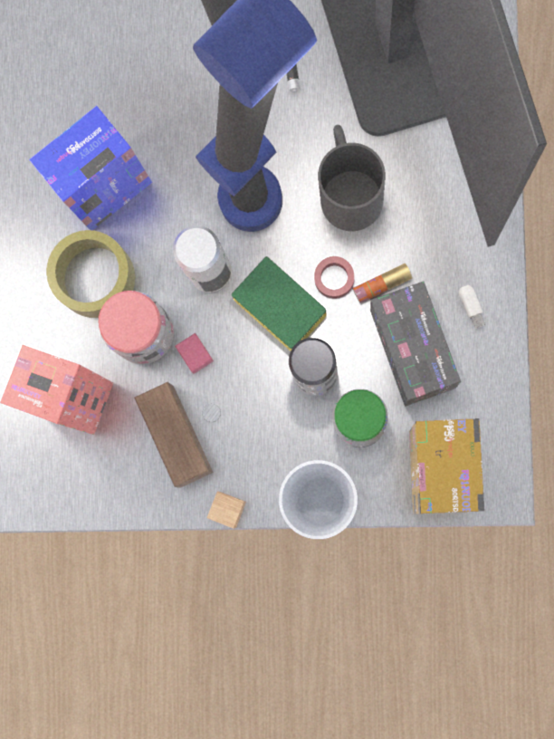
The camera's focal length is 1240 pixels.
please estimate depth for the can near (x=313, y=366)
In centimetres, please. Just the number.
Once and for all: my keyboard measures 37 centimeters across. 136
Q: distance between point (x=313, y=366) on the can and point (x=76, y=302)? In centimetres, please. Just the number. 31
